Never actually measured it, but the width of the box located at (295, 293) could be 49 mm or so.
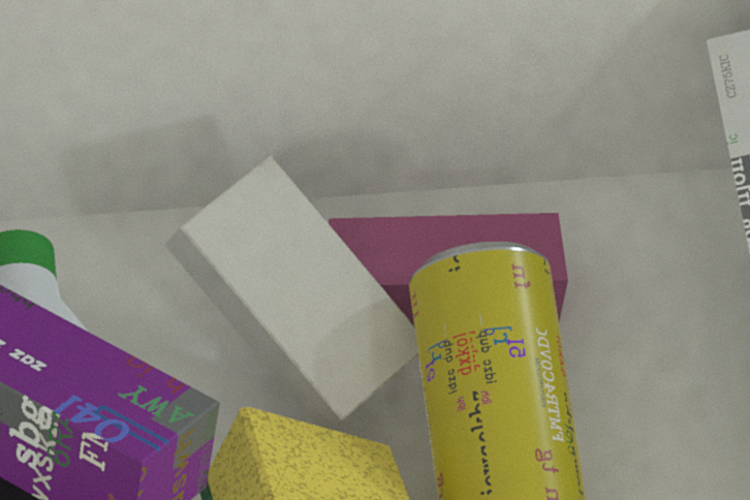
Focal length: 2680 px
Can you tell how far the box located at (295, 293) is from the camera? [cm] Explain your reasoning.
Physical span ≈ 5.3 cm
Opposite edges: (243, 338), (349, 249)
Span in pixels = sqrt((349 - 243)^2 + (338 - 249)^2) = 138 px
Depth = focal length * physical span / span in pixels = 2680 * 5.3 / 138 = 102.9 cm
